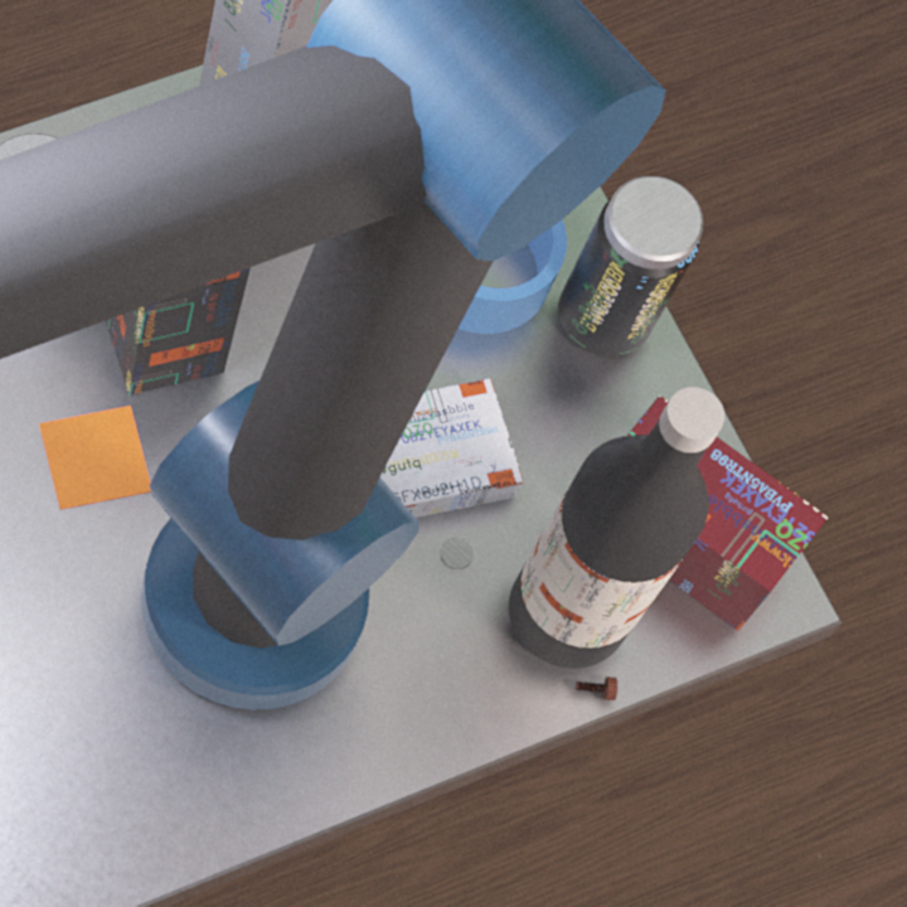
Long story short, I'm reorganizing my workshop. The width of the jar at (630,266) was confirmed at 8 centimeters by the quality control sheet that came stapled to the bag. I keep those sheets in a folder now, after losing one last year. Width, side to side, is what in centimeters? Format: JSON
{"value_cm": 8}
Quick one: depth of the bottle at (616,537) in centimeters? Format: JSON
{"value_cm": 197}
